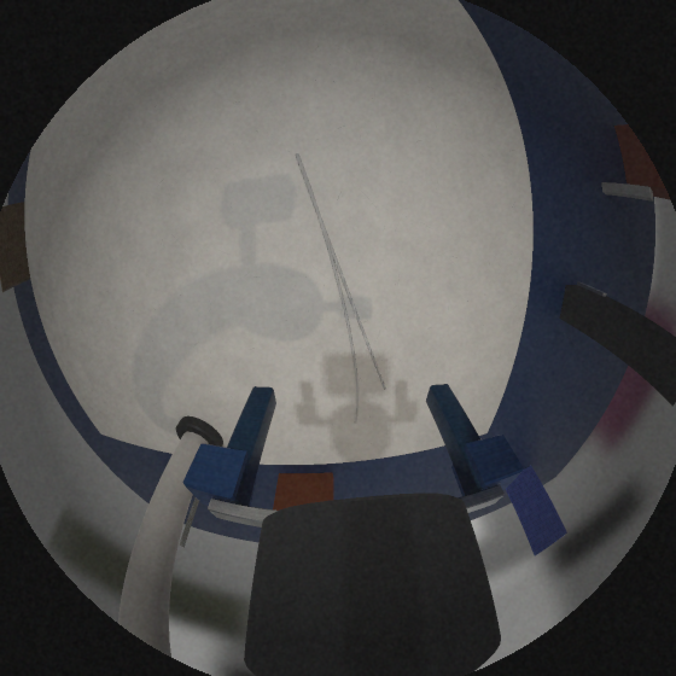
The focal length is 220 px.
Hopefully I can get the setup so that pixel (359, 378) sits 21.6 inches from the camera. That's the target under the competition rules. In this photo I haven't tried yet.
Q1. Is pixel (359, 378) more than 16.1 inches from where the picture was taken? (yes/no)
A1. no

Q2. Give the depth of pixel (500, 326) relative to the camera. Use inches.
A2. The depth is 9.6 inches.

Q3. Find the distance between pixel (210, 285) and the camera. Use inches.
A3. Pixel (210, 285) sits about 8.4 inches away.

